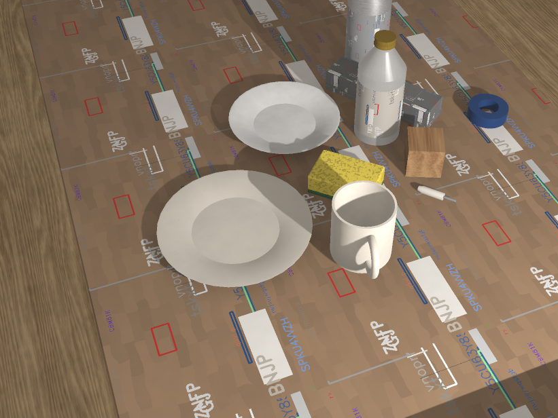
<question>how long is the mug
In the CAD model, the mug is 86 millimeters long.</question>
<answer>86 millimeters</answer>
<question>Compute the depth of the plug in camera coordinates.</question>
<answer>~784 millimeters</answer>
